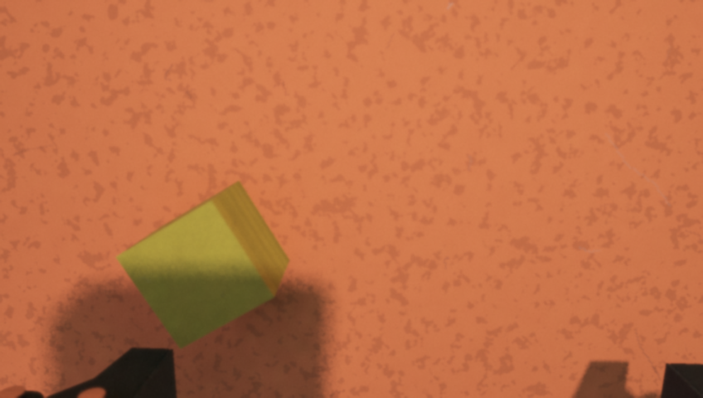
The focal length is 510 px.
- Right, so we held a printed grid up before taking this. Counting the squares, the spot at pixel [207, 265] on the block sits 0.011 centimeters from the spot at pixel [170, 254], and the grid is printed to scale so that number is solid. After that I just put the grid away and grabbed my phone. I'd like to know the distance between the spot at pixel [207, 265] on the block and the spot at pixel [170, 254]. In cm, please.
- It looks closer to 0.8 centimeters, so I'd double-check that 0.011 centimeters.
